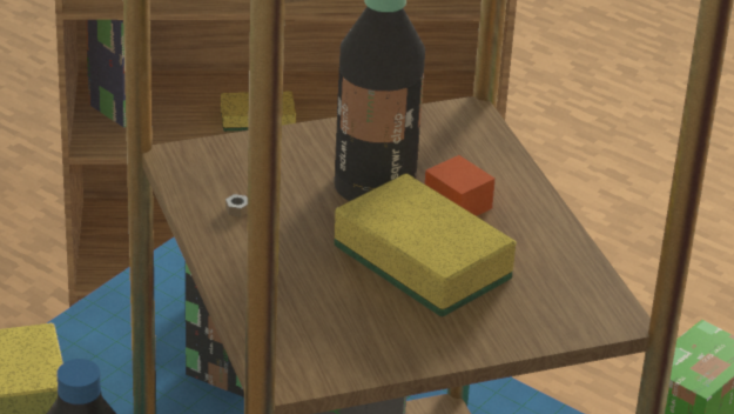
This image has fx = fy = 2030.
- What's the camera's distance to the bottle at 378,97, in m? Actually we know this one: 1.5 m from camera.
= 1.5
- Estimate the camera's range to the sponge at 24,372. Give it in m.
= 1.83
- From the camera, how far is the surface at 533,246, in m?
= 1.53
